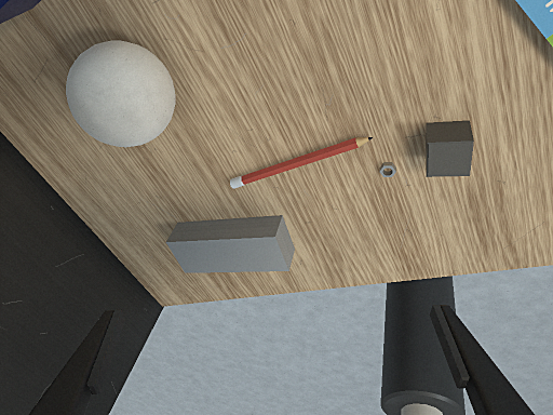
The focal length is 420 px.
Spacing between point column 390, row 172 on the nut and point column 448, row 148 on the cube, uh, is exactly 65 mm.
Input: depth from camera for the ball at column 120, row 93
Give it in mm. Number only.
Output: 288
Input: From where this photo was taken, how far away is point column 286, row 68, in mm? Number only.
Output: 322
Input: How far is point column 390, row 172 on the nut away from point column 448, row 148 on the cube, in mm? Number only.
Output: 65
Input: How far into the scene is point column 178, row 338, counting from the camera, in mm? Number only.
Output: 3061
